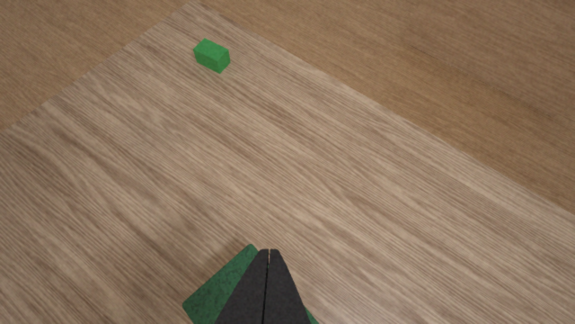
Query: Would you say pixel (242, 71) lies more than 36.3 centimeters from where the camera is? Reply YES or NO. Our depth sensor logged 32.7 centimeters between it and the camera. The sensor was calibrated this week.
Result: NO
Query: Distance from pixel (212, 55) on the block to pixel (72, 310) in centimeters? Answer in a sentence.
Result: The segment joining pixel (212, 55) on the block and pixel (72, 310) has a length of 26 centimeters.
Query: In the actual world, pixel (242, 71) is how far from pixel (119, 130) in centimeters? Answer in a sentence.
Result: A string stretched from pixel (242, 71) to pixel (119, 130) would measure 14.4 centimeters.
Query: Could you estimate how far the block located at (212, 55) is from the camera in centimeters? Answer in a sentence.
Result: The camera is separated from the block located at (212, 55) by 30.6 centimeters.
